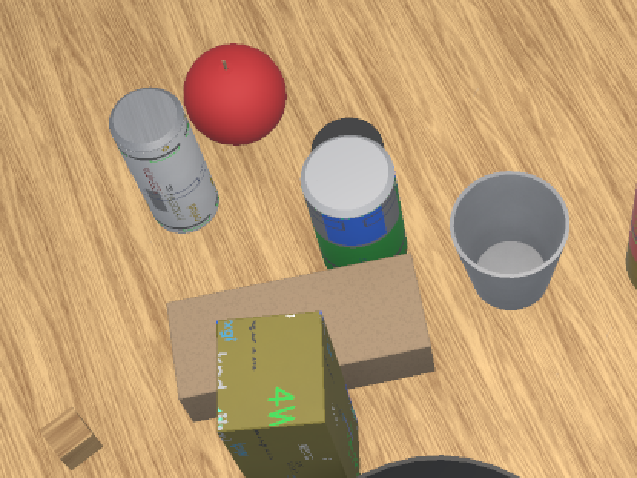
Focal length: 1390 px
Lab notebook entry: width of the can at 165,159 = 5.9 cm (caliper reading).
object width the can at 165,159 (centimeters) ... 5.9
